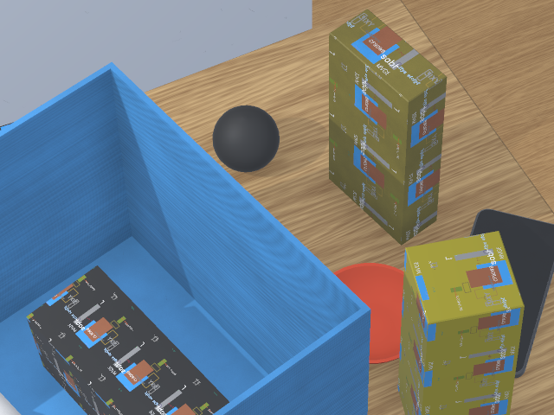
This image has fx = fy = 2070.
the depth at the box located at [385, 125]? 1.65m
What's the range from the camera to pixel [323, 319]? 1.51m
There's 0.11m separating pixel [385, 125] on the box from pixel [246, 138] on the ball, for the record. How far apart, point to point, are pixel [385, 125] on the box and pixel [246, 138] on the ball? 0.11m
